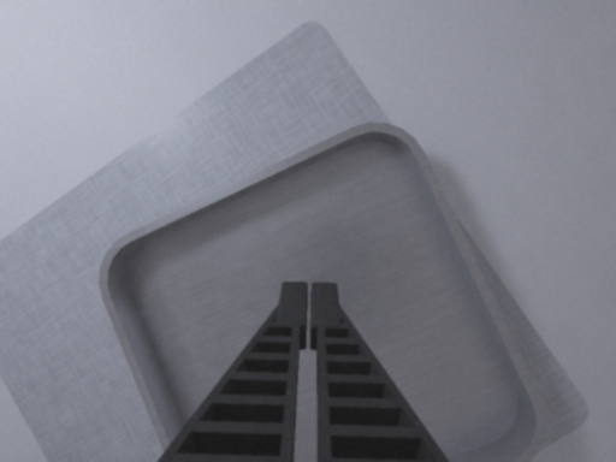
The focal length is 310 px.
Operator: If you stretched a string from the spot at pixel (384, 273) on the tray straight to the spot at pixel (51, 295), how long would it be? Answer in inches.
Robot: 11 inches
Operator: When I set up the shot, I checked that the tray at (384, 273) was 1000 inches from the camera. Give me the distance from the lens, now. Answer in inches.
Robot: About 9.2 inches, going by the photo. Is 1000 inches a typo?
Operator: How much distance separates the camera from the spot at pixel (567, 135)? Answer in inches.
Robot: 9 inches
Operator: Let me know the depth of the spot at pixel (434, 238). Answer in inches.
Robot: 9.1 inches
